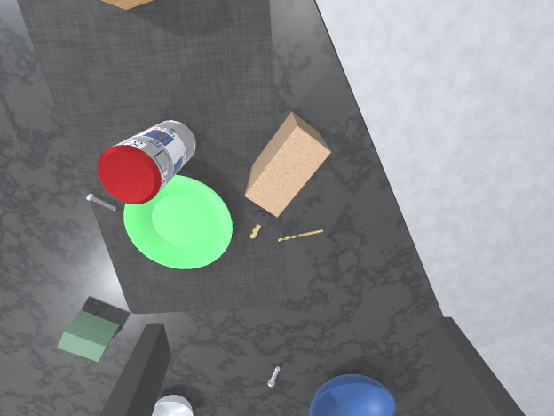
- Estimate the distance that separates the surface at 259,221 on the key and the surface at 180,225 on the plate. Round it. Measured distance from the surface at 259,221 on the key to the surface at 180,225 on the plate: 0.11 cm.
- About 0.11 m, going by the photo. Is 0.11 cm a typo?
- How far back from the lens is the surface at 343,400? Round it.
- 0.59 m
